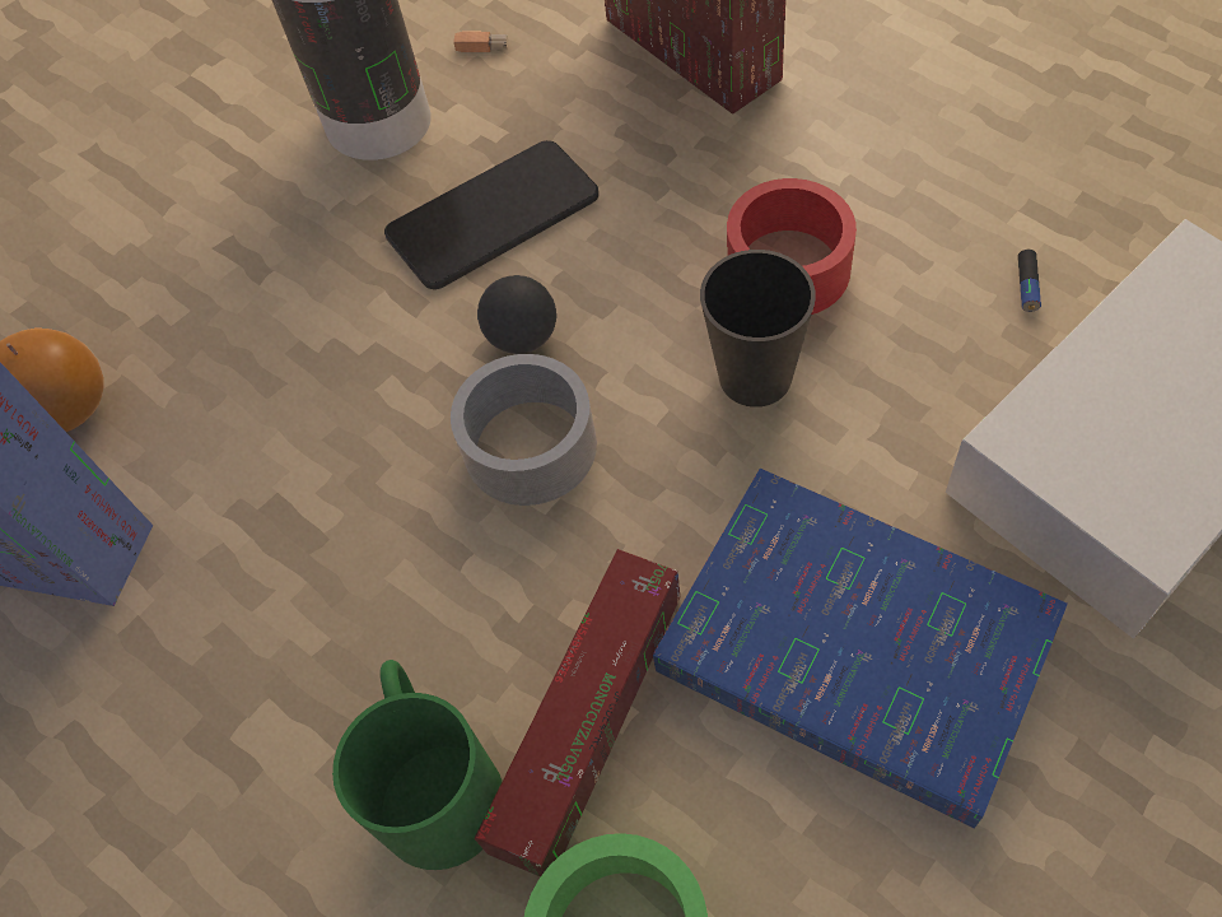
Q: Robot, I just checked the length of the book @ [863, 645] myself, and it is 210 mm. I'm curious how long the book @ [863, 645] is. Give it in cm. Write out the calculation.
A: True size: about 21.0 cm (given)
So the length is 21.0 cm.
